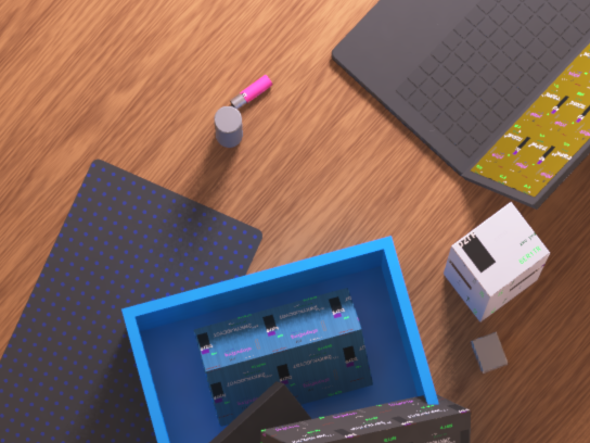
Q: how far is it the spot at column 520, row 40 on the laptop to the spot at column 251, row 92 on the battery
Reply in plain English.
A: Measured in 3D, the distance from the spot at column 520, row 40 on the laptop to the spot at column 251, row 92 on the battery is 0.31 m.
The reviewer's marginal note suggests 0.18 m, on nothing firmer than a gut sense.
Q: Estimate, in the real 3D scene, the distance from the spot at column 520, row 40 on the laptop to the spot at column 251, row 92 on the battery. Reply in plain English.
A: Measured point to point, the spot at column 520, row 40 on the laptop and the spot at column 251, row 92 on the battery are 0.31 m apart.
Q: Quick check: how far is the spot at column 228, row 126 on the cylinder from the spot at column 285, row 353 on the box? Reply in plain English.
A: The segment joining the spot at column 228, row 126 on the cylinder and the spot at column 285, row 353 on the box has a length of 0.26 m.
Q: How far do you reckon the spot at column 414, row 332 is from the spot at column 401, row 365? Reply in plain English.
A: In the real scene, the spot at column 414, row 332 and the spot at column 401, row 365 are separated by 0.12 m, point to point.
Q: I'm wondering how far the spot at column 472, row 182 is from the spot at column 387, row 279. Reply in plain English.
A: The spot at column 387, row 279 and the spot at column 472, row 182 are 0.16 m apart.
